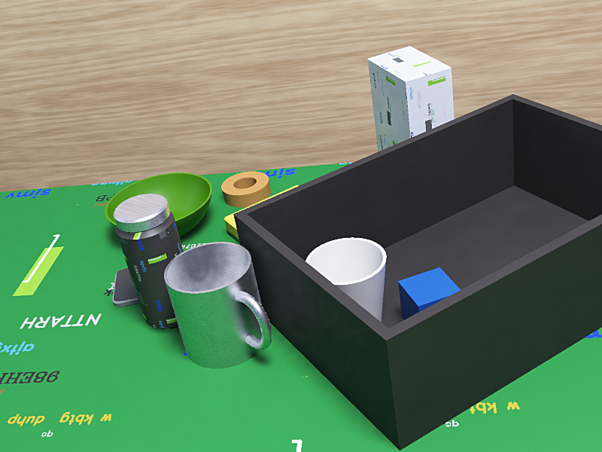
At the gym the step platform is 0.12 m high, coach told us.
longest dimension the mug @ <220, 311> Somewhere around 0.127 m.
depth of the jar Around 0.794 m.
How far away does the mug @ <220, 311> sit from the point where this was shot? Close to 0.748 m.
